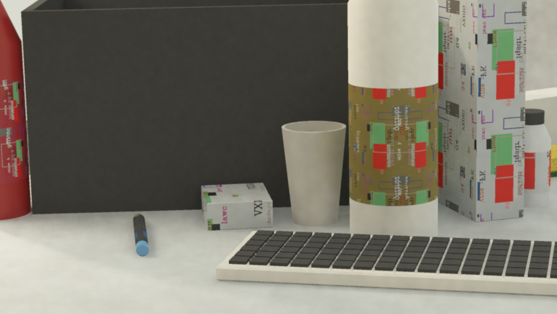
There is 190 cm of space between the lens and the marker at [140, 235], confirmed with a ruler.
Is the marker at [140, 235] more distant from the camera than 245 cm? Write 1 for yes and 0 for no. 0
